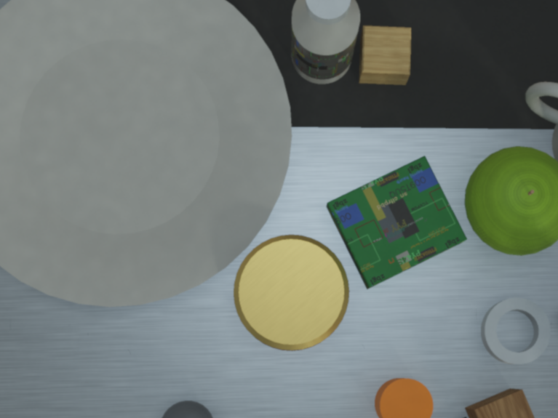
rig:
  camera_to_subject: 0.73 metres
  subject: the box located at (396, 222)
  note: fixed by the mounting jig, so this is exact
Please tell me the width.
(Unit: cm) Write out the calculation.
Distance = 73.0 cm (your figure)
Opposite edges: (346, 246), (445, 197)
Apparent size = √((445 − 346)² + (246 − 197)²) = 110 px
Focal length ≈ 1210 px
Physical size = distance × apparent size / focal length = 73.0 × 110 / 1210 = 6.6 cm
